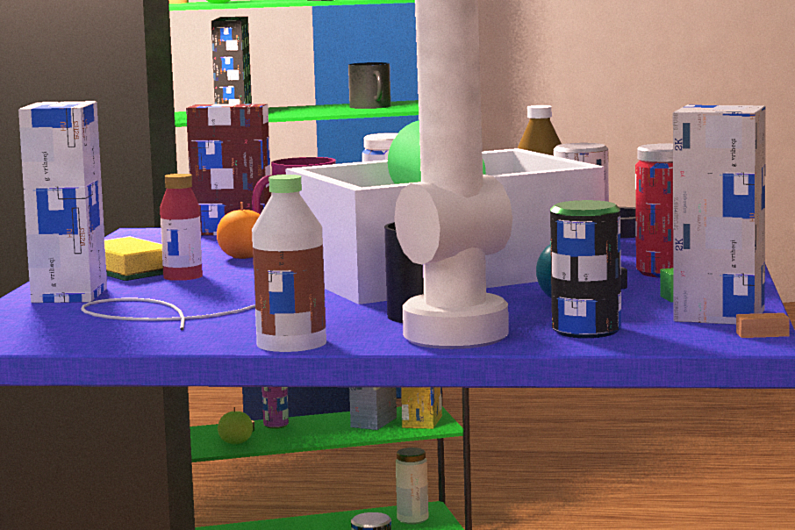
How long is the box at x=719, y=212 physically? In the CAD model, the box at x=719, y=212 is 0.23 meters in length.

According to the information above, 0.23 meters.

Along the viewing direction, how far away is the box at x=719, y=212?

Depth: 1.75 meters.

